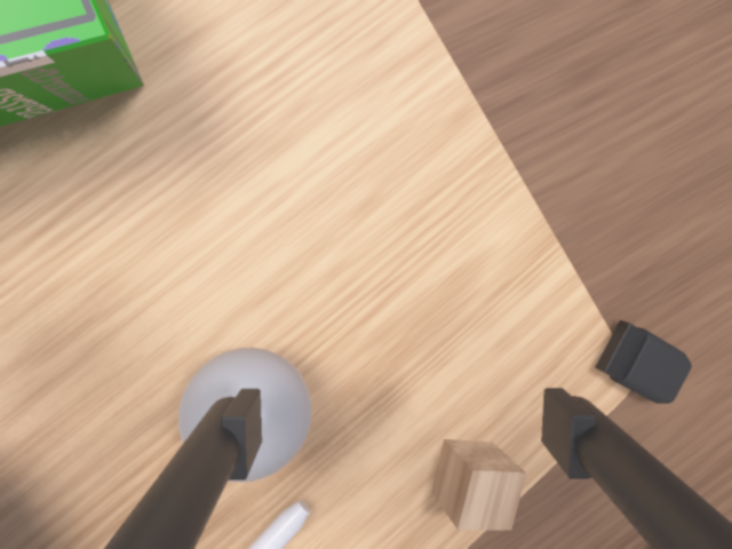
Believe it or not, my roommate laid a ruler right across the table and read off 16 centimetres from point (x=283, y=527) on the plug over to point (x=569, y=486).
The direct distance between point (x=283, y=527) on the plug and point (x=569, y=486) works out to 16 centimetres.
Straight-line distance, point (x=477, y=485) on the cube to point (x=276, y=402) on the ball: 10.7 centimetres.
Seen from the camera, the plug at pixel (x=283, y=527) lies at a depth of 21.2 centimetres.
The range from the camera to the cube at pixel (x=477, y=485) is 21.5 centimetres.
